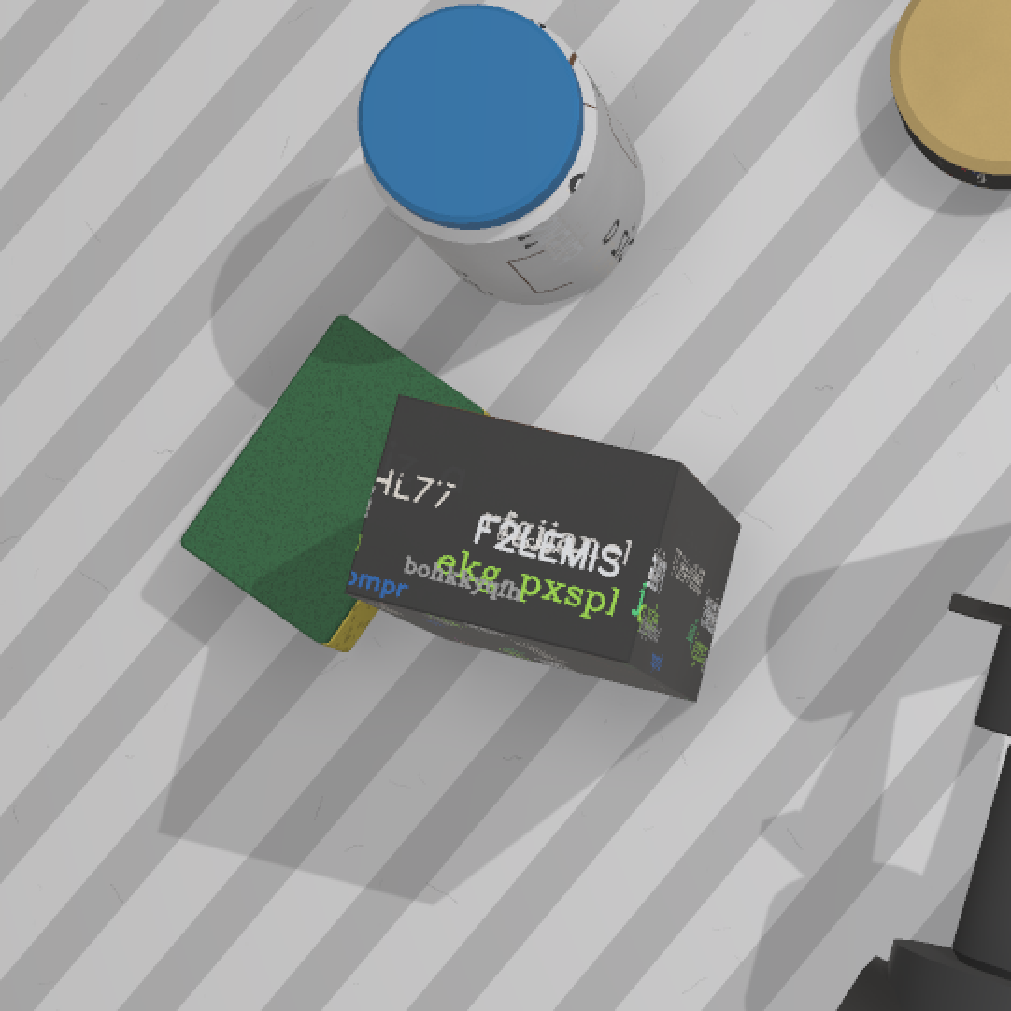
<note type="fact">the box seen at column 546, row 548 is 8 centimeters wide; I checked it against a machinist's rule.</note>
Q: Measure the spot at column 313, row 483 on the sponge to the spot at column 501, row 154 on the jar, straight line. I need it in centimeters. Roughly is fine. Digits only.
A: 16
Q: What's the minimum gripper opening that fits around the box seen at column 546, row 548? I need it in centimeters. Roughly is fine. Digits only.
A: 8
